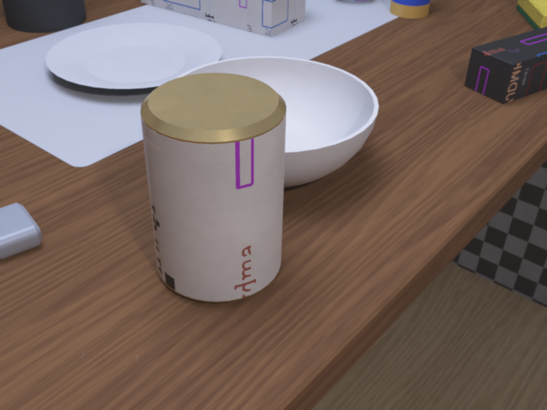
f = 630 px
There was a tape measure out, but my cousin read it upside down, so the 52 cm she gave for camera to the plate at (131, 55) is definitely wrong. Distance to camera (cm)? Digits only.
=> 63.7
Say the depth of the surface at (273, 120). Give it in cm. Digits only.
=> 30.9
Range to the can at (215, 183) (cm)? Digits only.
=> 30.7
